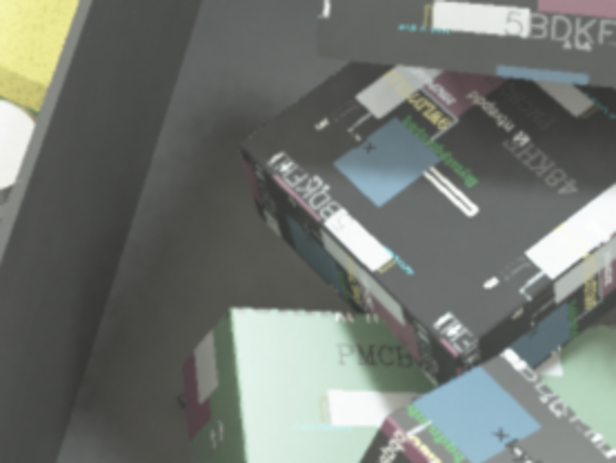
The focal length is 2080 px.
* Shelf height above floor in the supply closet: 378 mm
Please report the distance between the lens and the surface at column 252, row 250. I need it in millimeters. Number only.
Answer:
978
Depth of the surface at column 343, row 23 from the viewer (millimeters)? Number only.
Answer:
754
